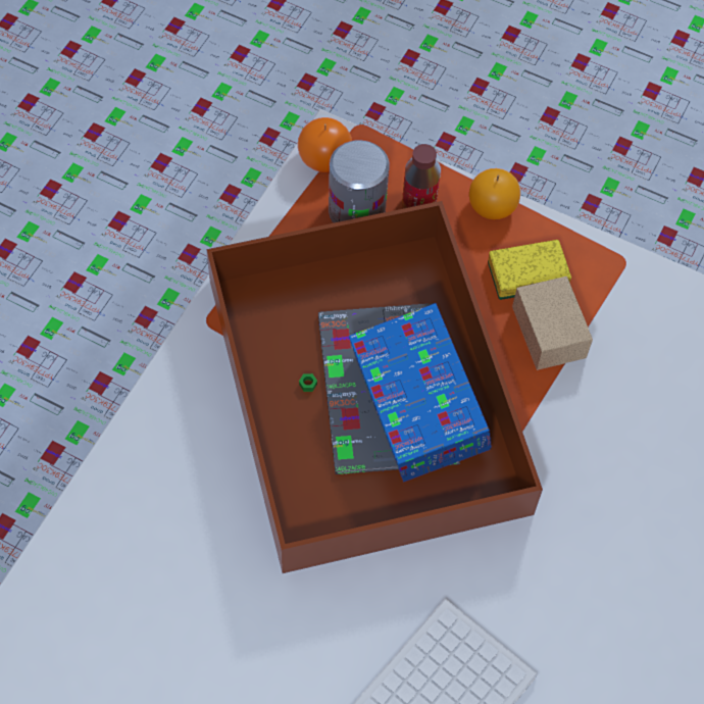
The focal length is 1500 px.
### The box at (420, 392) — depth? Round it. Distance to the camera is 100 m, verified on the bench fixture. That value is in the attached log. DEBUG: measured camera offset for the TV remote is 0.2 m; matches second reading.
I think there's been a mix-up: it looks like 1.7 m, not 100 m.

